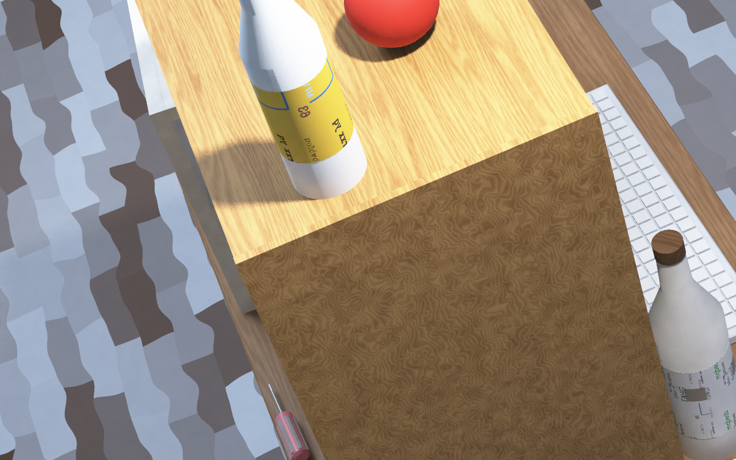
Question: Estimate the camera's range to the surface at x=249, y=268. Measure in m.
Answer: around 1.54 meters

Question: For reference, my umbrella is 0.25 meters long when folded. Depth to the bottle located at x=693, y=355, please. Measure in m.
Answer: around 1.98 meters

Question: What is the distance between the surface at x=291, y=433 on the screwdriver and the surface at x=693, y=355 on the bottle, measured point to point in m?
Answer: around 0.49 meters

